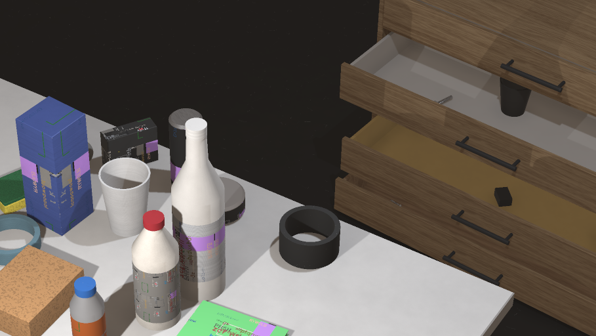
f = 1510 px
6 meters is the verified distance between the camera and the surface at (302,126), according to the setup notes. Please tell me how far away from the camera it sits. Depth: 6 meters.
